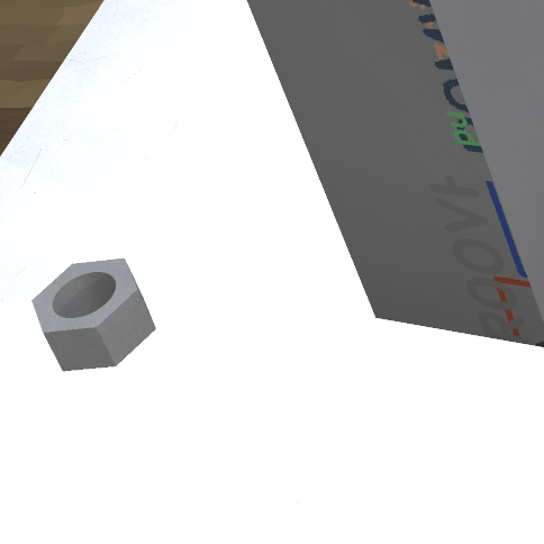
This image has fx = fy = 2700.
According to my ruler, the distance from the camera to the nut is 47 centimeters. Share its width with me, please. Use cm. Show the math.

Distance ≈ 47.0 cm (given)
Edges: (46, 337), (141, 292)
Apparent size = √((141 − 46)² + (337 − 292)²) = 105 px
Physical size = distance × apparent size / focal length = 47.0 × 105 / 2700 = 1.8 cm
